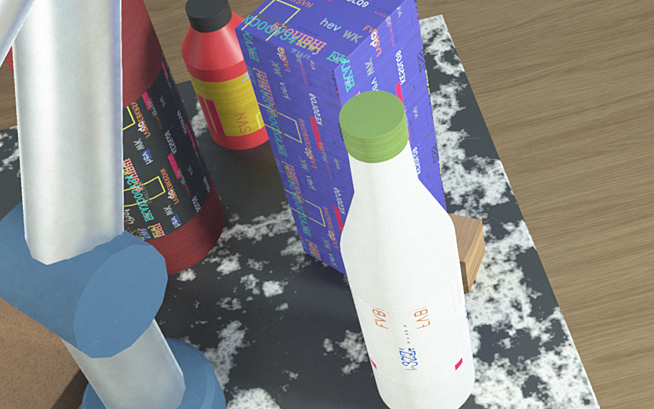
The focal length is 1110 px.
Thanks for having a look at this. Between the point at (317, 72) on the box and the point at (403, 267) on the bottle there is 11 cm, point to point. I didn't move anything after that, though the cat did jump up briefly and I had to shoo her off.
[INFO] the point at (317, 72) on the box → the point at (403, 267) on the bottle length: 11 cm
